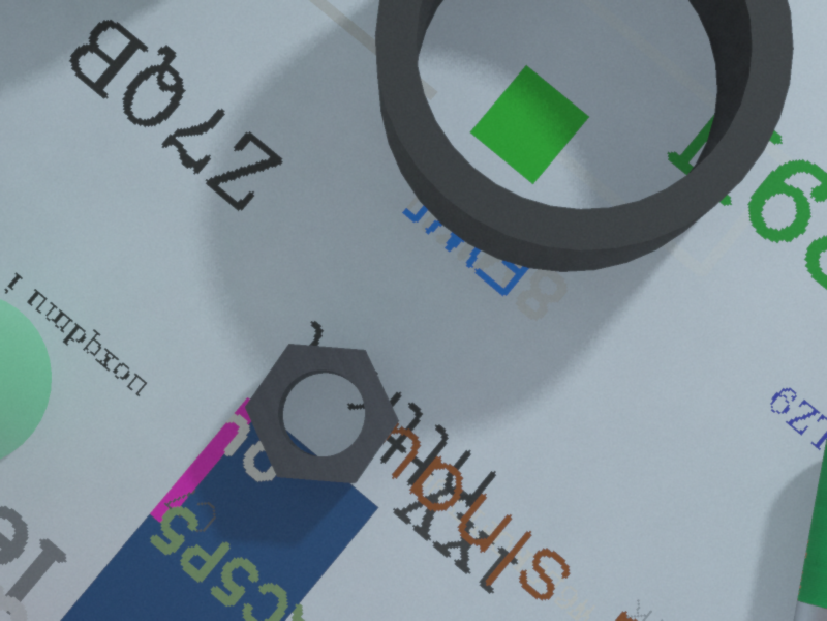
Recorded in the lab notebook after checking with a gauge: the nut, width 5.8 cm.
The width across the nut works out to 5.8 cm.
